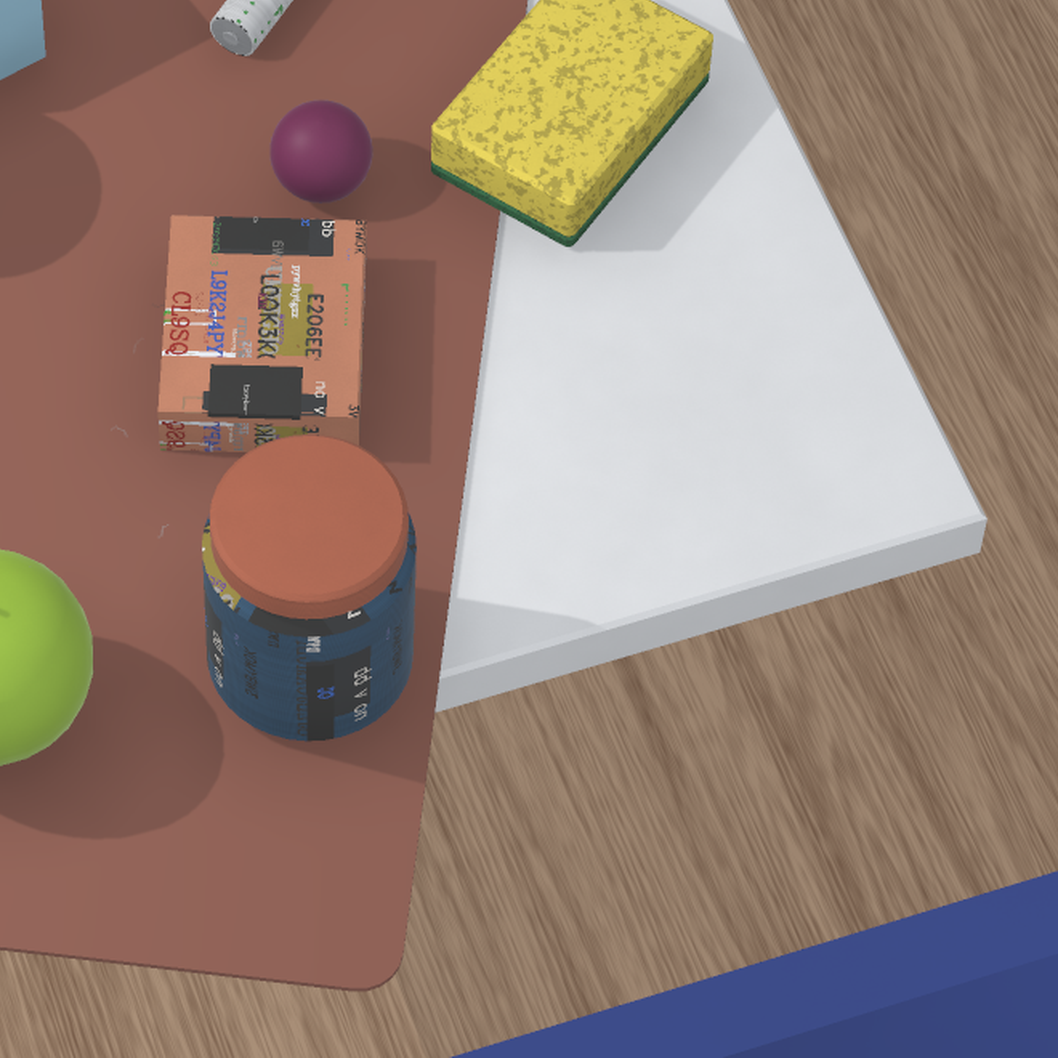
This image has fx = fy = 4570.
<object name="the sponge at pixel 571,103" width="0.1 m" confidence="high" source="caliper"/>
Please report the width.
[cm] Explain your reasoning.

True size = 10.0 cm (from the question)
There's nothing to calculate: the width is 10.0 cm.
